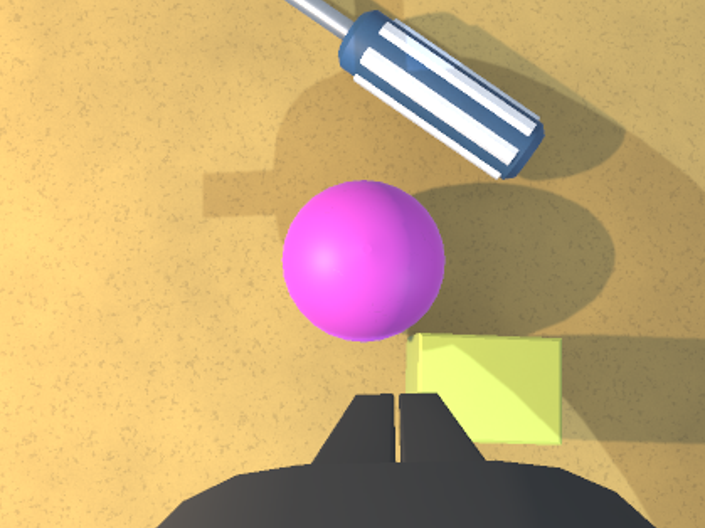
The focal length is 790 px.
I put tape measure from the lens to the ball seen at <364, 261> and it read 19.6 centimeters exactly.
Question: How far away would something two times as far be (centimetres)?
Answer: 39.2 centimeters.

